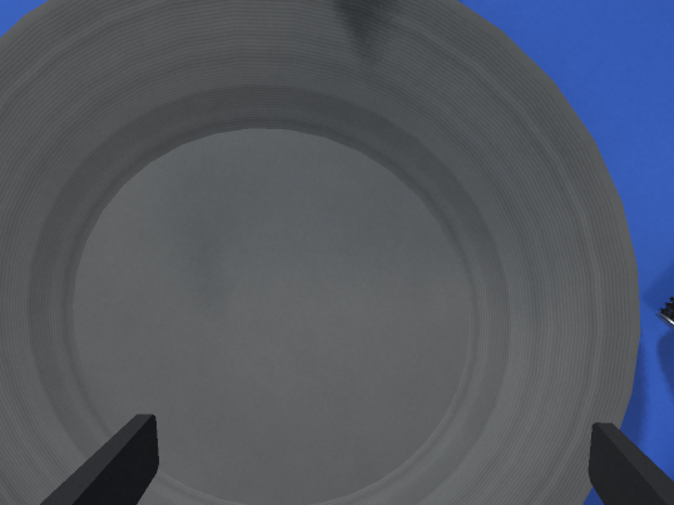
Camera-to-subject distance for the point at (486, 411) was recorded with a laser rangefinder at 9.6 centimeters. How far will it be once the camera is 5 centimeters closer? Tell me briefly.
It works out to 4.6 centimeters.
